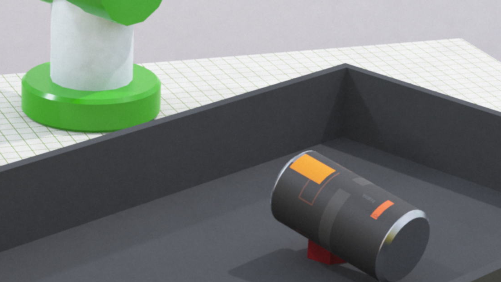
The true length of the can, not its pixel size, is 0.13 m.
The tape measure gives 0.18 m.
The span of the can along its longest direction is 0.18 m.
